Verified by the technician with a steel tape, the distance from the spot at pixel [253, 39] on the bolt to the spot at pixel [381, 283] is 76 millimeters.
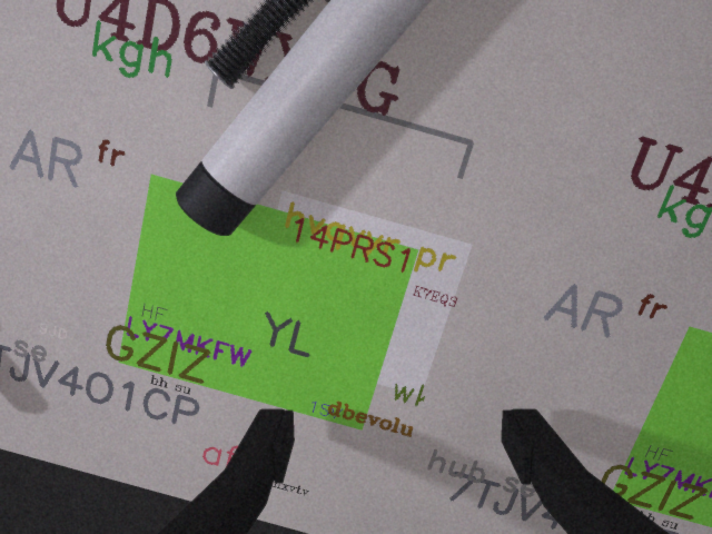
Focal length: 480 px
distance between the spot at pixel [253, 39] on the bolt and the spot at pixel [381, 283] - 76 millimeters
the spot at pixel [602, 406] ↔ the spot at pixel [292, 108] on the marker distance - 131 millimeters
